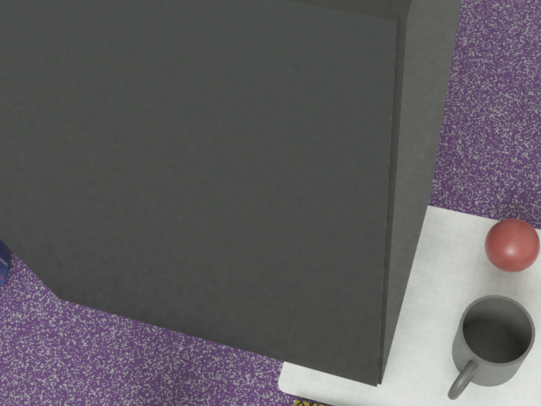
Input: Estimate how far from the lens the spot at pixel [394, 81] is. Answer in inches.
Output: ~14.4 inches.
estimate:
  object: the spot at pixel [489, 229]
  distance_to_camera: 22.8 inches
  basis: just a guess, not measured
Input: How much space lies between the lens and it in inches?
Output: ~34.6 inches.
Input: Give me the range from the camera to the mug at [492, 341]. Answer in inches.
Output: ~33.8 inches.
